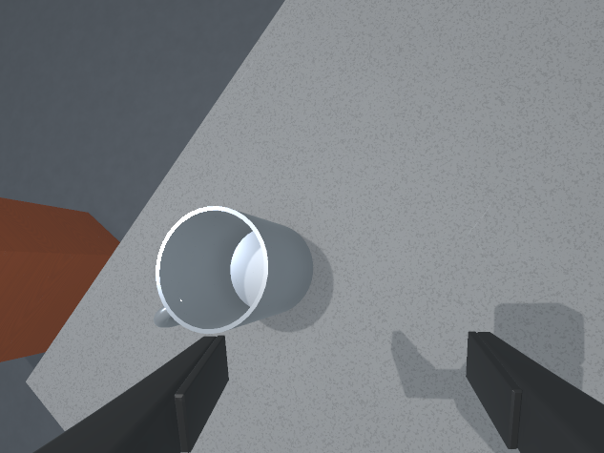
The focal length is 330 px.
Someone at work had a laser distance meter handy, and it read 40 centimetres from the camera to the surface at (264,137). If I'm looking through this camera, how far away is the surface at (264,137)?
40 centimetres
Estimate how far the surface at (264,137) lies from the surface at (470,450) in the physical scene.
38.3 centimetres
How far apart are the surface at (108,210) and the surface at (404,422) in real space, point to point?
200 centimetres
